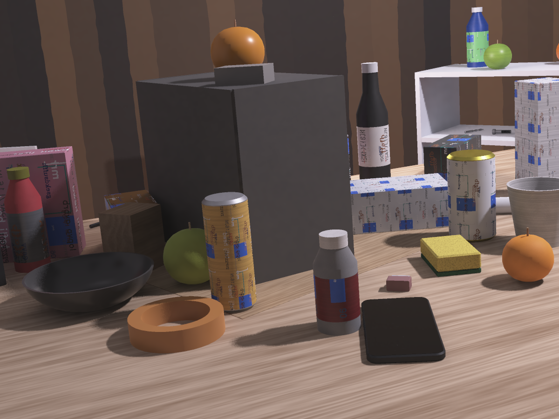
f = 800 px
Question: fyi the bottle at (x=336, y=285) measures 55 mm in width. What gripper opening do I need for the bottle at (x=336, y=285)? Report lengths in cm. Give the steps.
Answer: Real size ≈ 5.5 cm (from the question)
No estimate is needed, so the answer is 5.5 cm.
